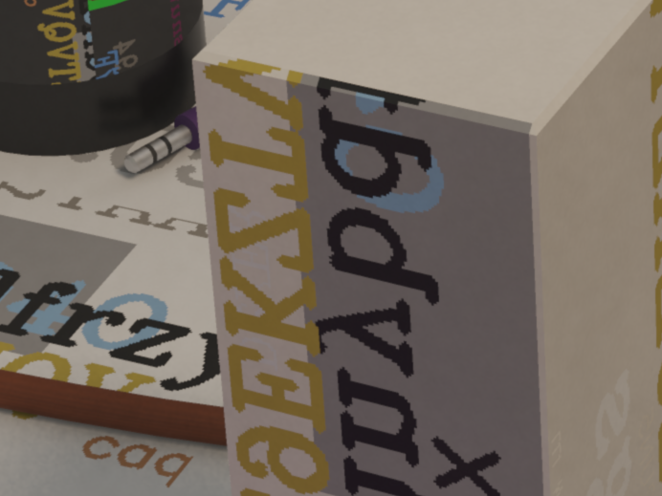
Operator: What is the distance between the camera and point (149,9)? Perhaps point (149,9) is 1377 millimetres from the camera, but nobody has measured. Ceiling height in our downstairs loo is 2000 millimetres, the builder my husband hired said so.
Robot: Approx. 735 millimetres.
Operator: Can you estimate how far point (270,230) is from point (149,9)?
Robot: Approx. 302 millimetres.
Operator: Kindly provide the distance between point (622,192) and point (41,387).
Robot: Approx. 251 millimetres.
